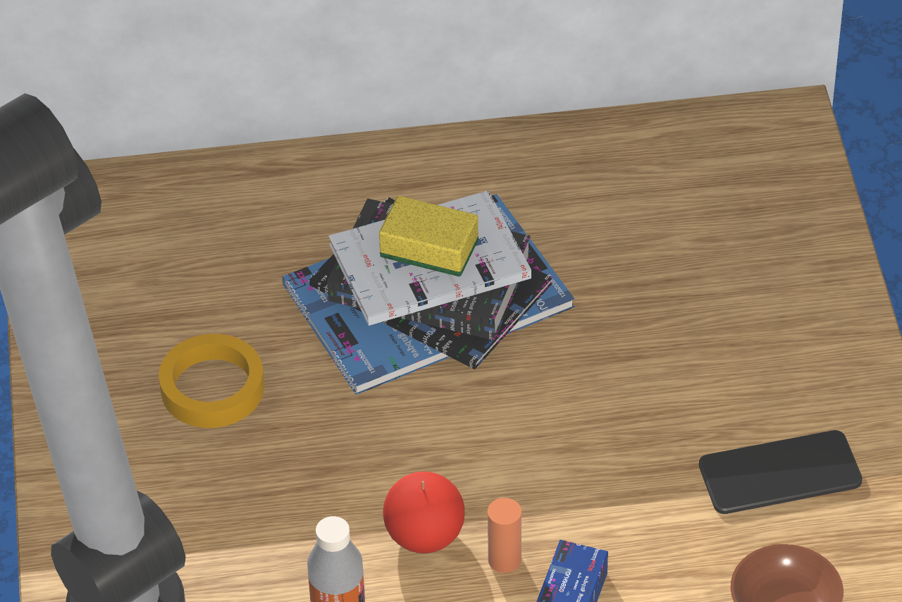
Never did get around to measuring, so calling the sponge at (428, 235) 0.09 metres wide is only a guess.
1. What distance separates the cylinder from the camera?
about 2.88 metres
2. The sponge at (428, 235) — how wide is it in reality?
about 0.06 metres
